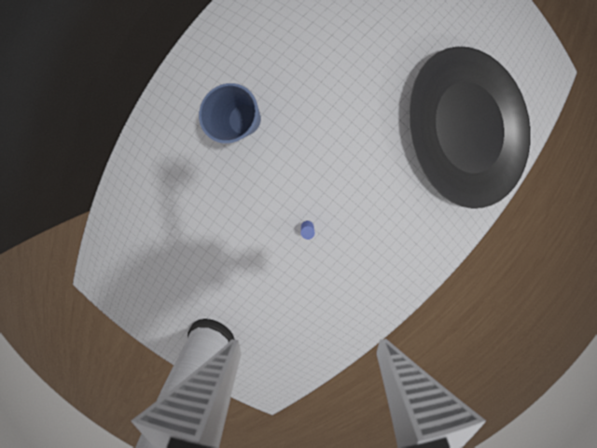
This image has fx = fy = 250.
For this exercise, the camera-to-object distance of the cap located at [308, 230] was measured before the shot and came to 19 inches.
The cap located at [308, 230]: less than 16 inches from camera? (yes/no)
no
